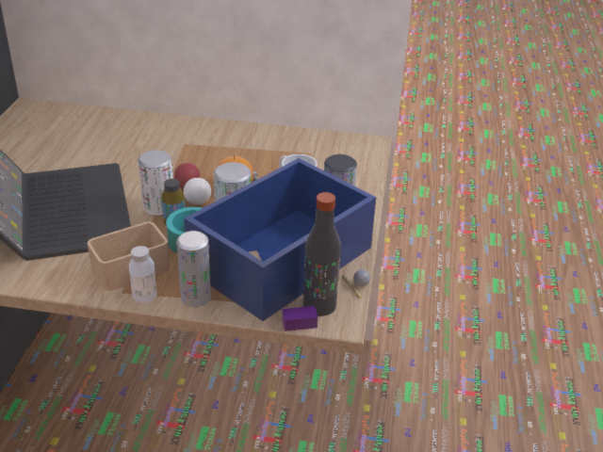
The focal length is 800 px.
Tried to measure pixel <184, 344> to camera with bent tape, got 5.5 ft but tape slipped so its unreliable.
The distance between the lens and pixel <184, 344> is 7.5 ft.
